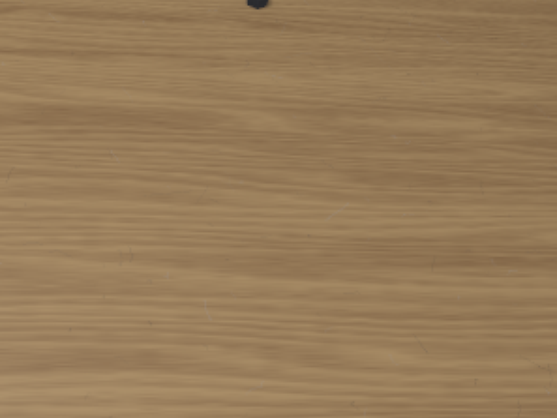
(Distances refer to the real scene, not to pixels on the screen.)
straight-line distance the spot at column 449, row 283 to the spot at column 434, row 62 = 6 inches
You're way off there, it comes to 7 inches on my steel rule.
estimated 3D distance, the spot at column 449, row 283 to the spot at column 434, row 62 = 7 inches
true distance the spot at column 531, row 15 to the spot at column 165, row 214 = 13 inches
